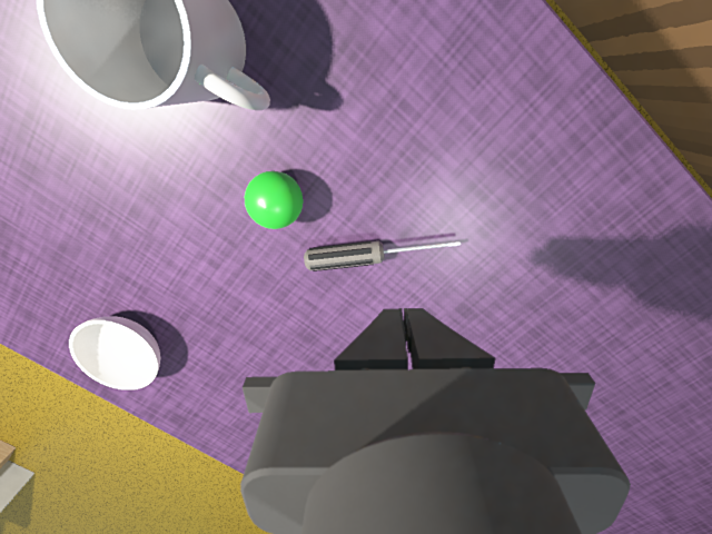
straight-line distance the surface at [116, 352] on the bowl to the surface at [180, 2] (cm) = 36
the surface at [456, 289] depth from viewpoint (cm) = 35.2
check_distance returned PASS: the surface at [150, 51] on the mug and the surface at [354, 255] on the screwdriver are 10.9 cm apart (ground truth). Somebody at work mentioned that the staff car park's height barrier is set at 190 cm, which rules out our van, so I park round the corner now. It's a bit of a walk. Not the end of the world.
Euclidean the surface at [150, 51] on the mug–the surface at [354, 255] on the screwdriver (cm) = 10.9
